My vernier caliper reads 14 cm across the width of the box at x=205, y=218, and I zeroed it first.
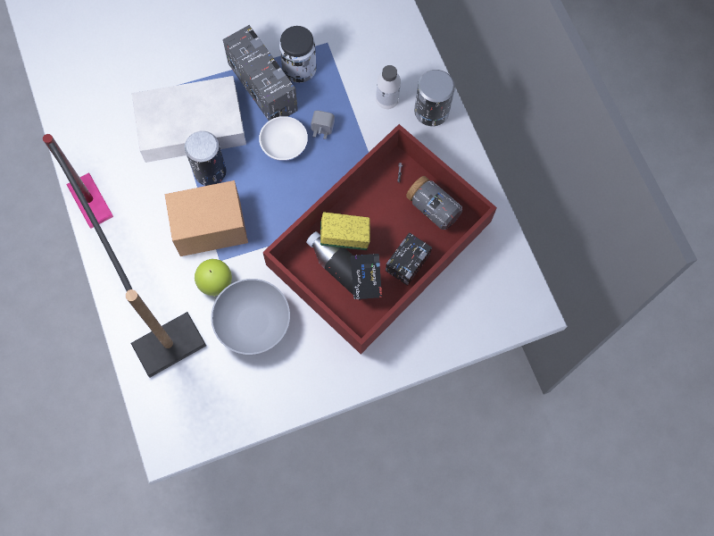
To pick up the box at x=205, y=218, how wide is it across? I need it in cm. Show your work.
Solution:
Real size = 14.0 cm, as given
There's nothing to calculate: the width is 14.0 cm.
